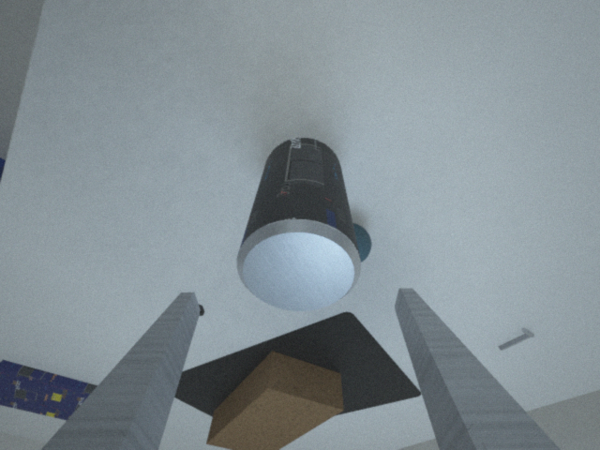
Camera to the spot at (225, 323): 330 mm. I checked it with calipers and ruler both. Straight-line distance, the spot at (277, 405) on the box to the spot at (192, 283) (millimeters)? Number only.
187
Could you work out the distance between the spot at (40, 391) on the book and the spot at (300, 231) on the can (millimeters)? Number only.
558
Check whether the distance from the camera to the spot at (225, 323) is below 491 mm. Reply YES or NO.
YES
